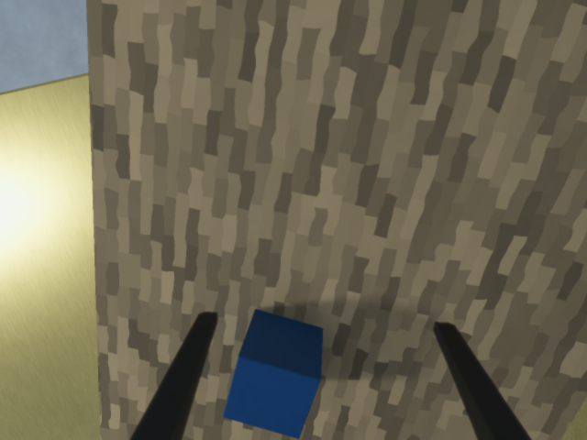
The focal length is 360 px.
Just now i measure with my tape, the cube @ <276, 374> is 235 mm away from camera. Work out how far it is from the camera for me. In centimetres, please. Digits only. 23.5
